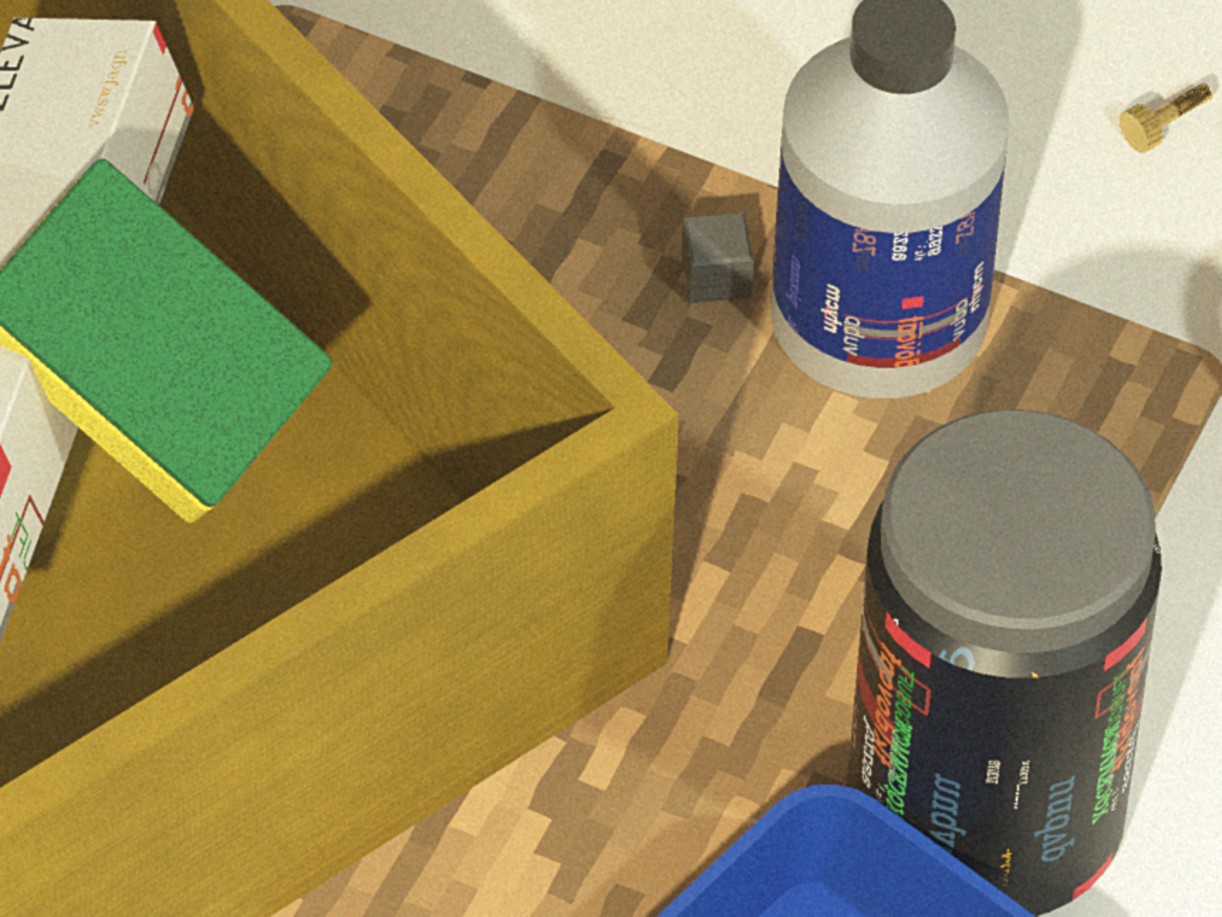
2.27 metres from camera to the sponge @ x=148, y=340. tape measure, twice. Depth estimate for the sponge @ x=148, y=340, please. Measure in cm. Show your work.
Depth = 227.0 cm (given)
So the depth is 227.0 cm.
